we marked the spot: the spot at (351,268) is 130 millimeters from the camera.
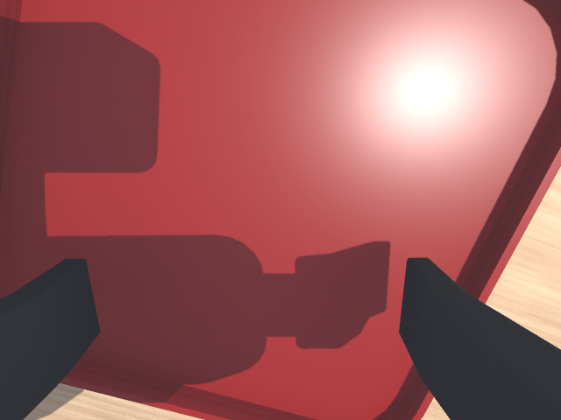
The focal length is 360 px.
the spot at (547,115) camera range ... 115 millimeters
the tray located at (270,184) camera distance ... 121 millimeters
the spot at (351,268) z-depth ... 130 millimeters
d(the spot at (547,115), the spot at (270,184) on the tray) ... 91 millimeters
